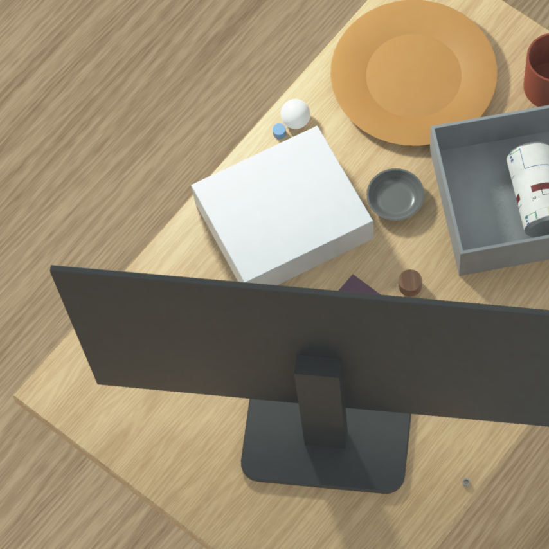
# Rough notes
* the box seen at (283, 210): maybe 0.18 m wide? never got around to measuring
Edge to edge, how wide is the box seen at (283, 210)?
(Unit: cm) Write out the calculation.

Distance: about 265.9 cm
Edge pixels: (217, 243), (348, 179)
Apparent size = sqrt((348 - 217)^2 + (243 - 179)^2) = 146 px
Focal length: about 1920 px
Real size = distance * apparent size / focal length = 265.9 * 146 / 1920 = 20.2 cm
